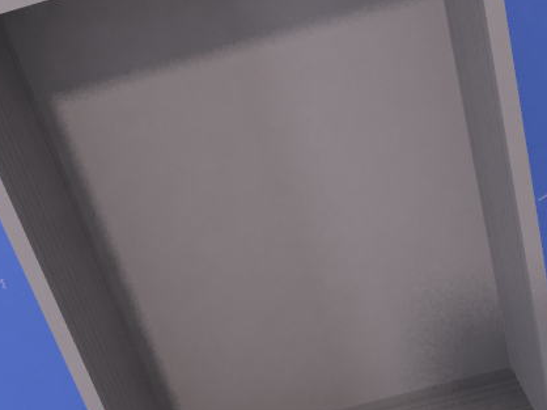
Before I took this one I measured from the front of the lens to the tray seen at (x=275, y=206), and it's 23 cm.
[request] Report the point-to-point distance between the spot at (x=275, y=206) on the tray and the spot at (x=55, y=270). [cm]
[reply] 6.5 cm
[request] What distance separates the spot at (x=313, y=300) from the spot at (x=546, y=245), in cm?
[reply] 7.2 cm
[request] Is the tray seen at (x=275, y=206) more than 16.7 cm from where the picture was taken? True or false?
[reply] true
